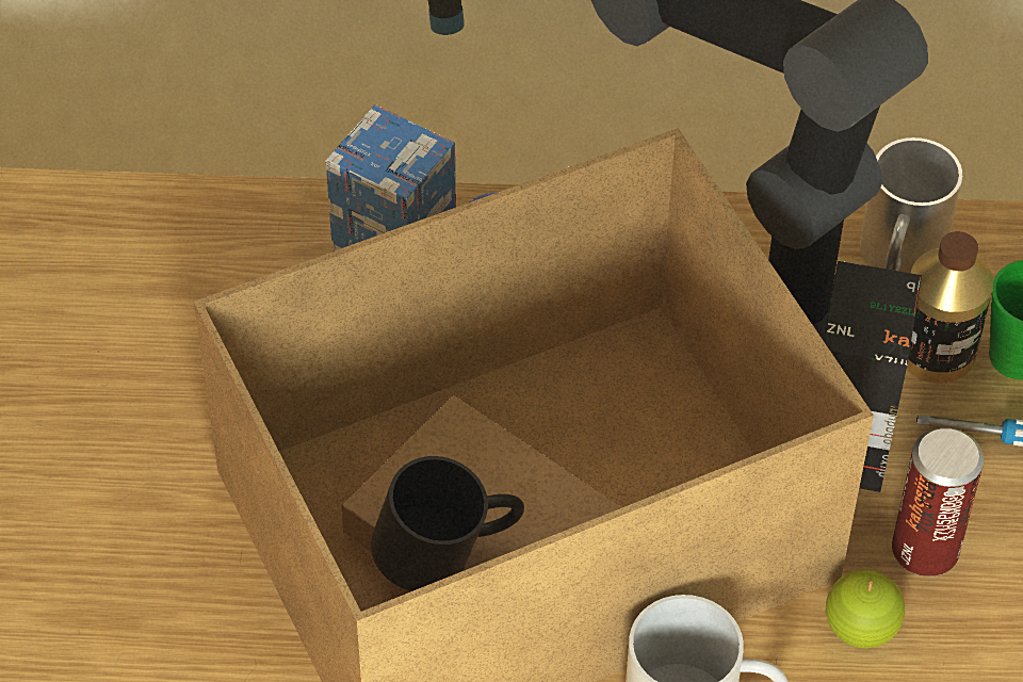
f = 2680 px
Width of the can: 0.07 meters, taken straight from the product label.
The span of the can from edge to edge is 0.07 meters.
